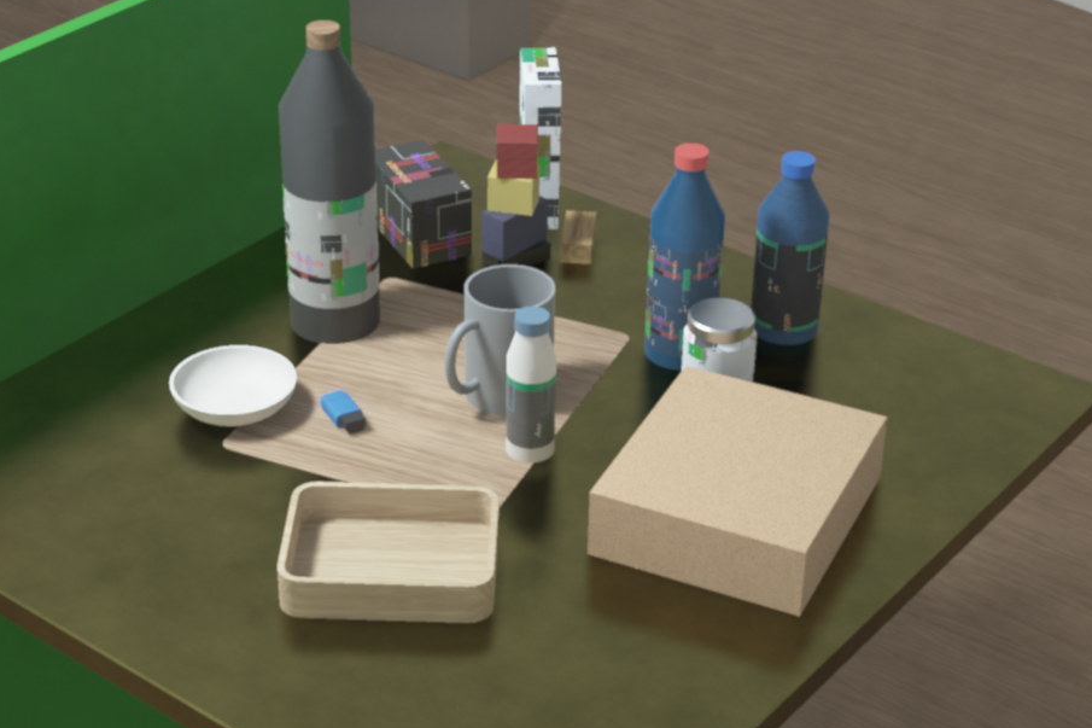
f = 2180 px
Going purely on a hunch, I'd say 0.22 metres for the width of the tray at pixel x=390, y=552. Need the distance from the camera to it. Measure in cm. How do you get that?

Actual size ≈ 18.0 cm
Opposite edges: (282, 548), (496, 555)
Apparent size = √((496 - 282)² + (555 - 548)²) = 214 px
Depth = focal length · actual size / apparent size = 2180 · 18.0 / 214 = 183.4 cm
